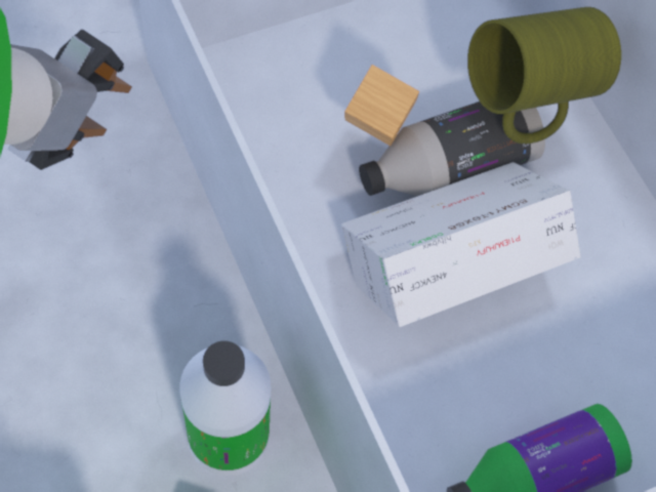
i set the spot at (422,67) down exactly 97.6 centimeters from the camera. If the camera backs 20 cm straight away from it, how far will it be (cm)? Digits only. 117.6
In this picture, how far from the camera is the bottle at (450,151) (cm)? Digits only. 87.2
